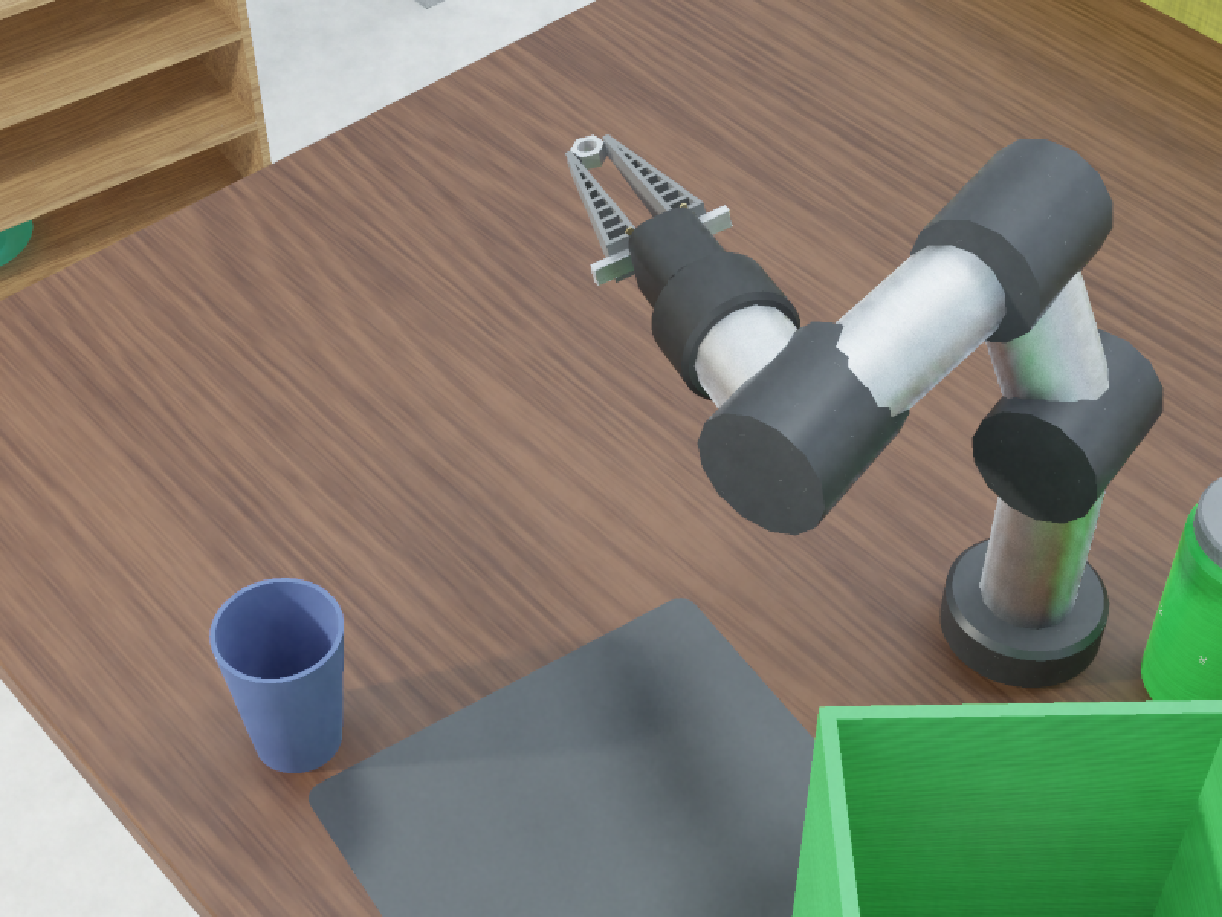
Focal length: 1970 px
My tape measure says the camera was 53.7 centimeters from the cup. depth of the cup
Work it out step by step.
Distance = 53.7 cm (from the question)
So the depth is 53.7 cm.
